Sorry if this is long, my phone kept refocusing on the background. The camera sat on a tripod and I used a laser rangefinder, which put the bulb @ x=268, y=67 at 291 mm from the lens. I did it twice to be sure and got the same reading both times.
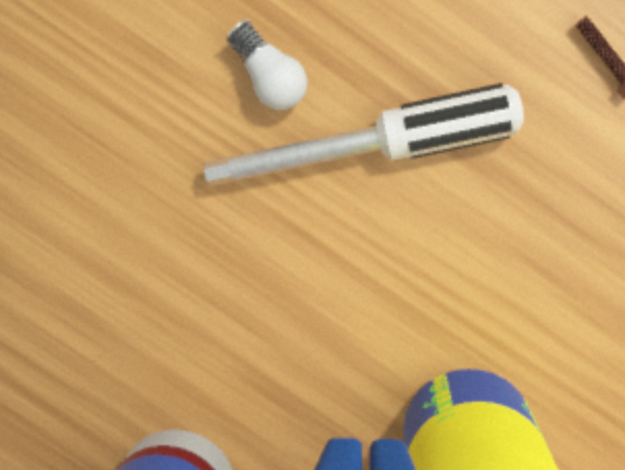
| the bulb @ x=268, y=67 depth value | 291 mm |
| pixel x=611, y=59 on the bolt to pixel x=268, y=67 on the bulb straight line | 136 mm |
